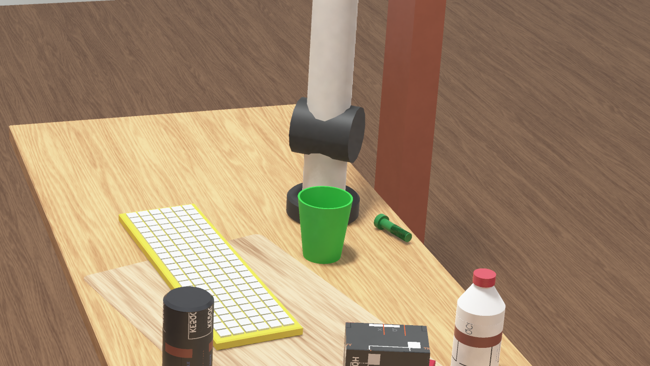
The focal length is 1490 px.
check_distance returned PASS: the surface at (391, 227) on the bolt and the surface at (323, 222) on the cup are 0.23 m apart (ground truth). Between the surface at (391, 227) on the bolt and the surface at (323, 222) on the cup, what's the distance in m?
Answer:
From the surface at (391, 227) on the bolt to the surface at (323, 222) on the cup it is 0.23 m.
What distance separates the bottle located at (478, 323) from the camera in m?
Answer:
The bottle located at (478, 323) is at a depth of 2.62 m.
